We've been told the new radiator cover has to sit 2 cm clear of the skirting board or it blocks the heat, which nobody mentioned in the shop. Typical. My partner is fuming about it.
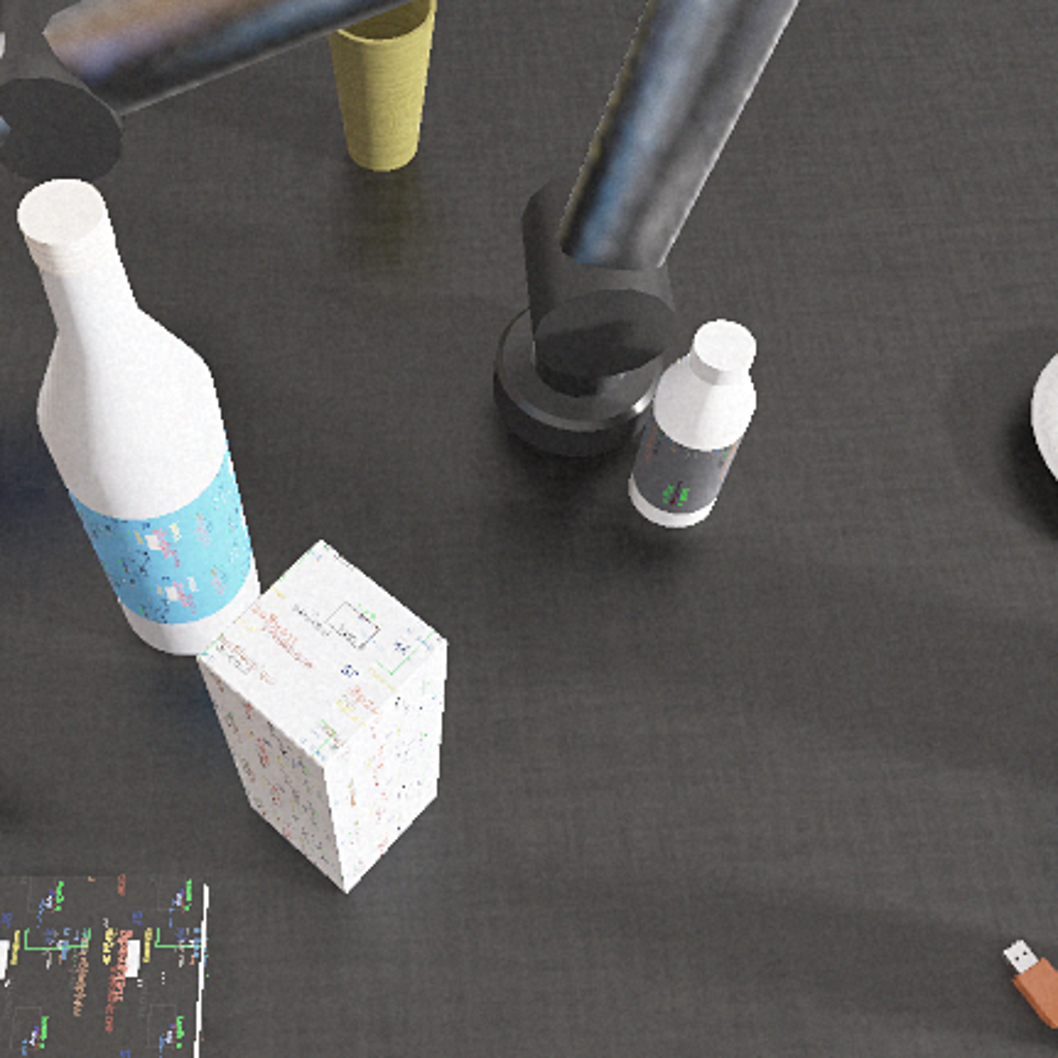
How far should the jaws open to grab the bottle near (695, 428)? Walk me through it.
Depth ≈ 65.1 cm
Opposite edges: (651, 408), (739, 437)
Apparent span = sqrt((739 - 651)^2 + (437 - 408)^2) = 93 px
Focal length ≈ 1260 px
Physical span = depth * apparent span / focal length = 65.1 * 93 / 1260 = 4.8 cm
